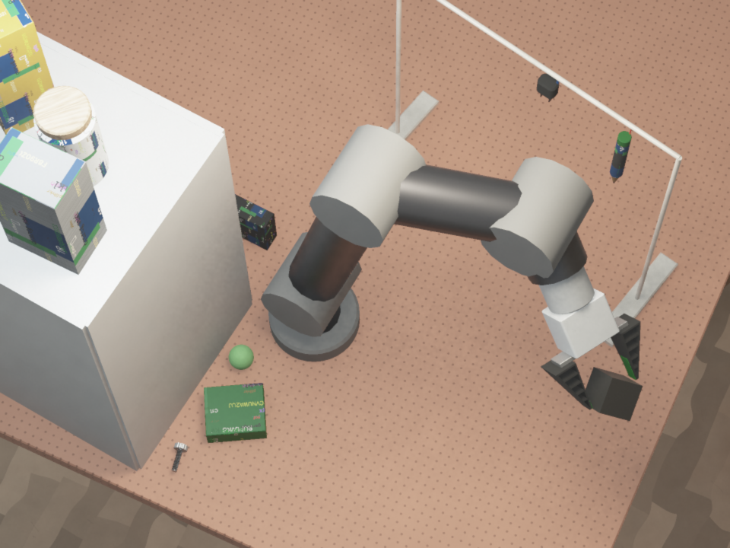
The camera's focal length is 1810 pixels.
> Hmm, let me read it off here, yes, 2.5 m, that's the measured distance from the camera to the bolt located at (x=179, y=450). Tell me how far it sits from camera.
2.5 m
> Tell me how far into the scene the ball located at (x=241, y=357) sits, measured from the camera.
2.53 m
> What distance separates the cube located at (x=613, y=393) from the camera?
2.23 m
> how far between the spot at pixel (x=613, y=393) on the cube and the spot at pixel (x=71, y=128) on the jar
0.74 m
